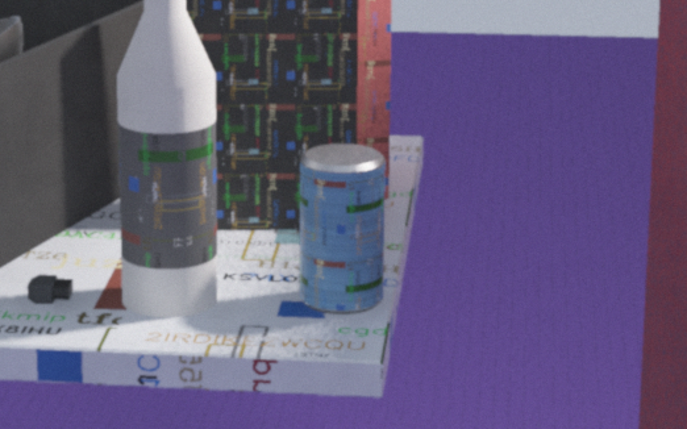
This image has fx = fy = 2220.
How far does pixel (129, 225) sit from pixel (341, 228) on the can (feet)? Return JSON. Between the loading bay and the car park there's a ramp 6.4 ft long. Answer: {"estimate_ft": 0.5}
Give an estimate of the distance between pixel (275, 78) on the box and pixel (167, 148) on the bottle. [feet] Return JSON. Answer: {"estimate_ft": 0.7}
